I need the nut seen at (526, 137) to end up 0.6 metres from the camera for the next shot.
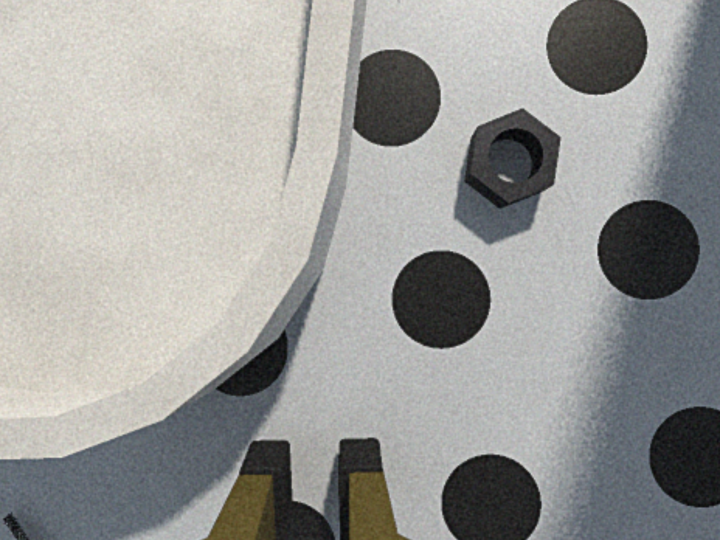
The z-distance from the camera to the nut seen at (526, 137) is 0.144 metres.
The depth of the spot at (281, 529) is 0.13 metres.
